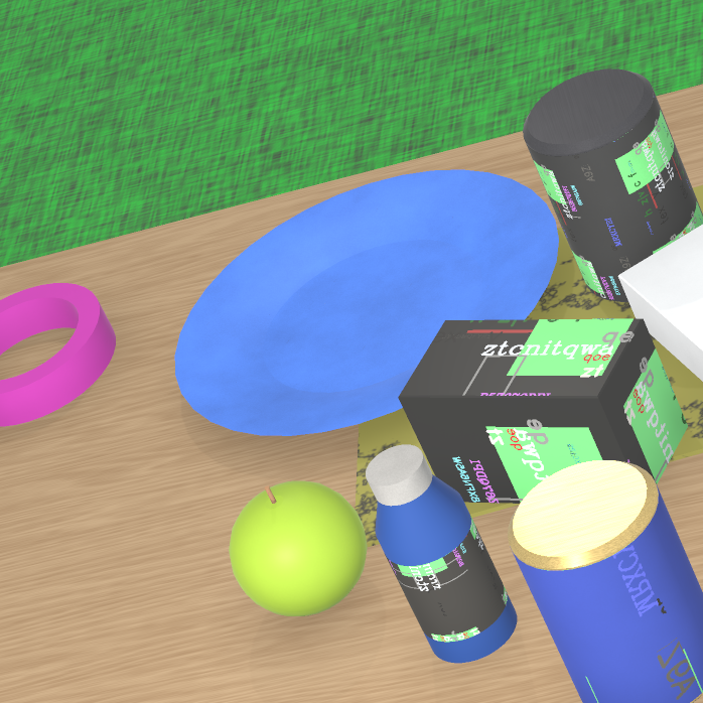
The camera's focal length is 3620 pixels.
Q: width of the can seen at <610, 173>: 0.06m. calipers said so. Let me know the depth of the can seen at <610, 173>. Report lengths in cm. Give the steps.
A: True size = 6.0 cm (from the question)
Edge pixels: (553, 209), (679, 156)
Size in pixels = sqrt((679 - 553)**2 + (209 - 156)**2) = 137 px
Depth = focal length * true size / size in pixels = 3620 * 6.0 / 137 = 158.5 cm
